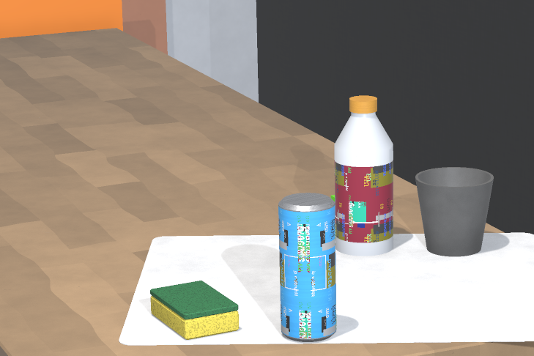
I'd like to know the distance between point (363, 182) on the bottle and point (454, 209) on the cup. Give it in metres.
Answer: 0.1 m
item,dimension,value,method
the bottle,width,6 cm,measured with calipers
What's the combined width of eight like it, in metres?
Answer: 0.48 m
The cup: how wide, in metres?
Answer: 0.07 m
